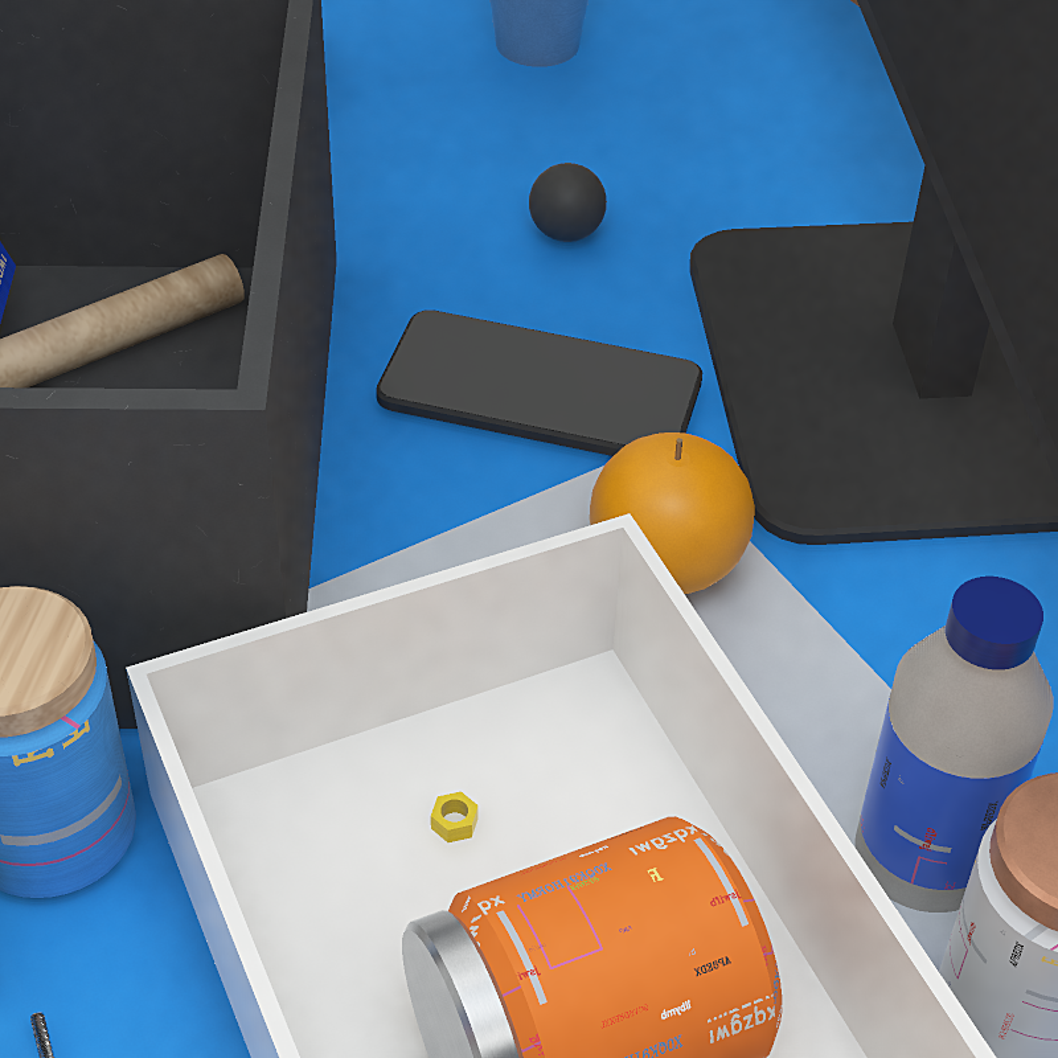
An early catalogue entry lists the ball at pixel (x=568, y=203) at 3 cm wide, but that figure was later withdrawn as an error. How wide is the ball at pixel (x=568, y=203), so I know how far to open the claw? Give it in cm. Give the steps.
Depth ≈ 97.3 cm
Opposite edges: (529, 202), (606, 202)
Size in the image = 606 - 529 = 77 px
Focal length ≈ 1930 px
Real size = depth × size in the image / focal length = 97.3 × 77 / 1930 = 3.9 cm
